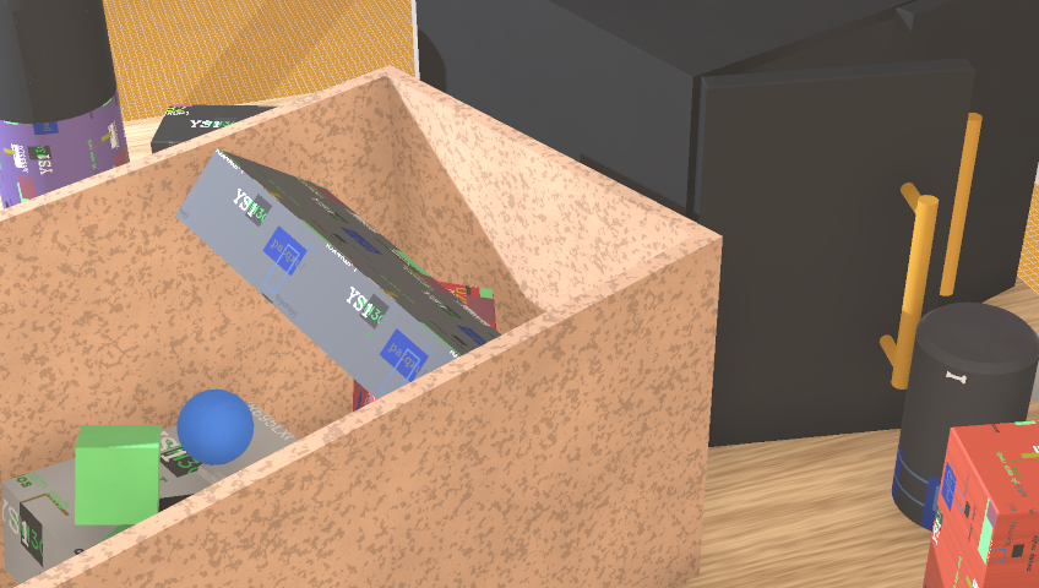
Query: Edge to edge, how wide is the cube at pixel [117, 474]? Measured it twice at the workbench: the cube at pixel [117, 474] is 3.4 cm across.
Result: From what you told me, 3.4 cm.
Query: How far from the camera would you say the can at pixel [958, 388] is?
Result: 72.7 cm from the camera.
